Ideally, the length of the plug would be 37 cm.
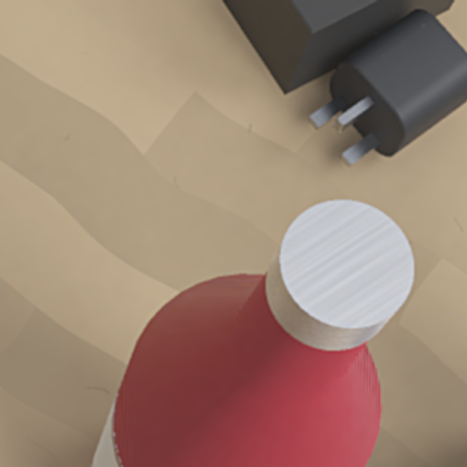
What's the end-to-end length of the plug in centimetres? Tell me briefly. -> 6.5 cm.
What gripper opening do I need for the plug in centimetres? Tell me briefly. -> Something like 4.5 cm.
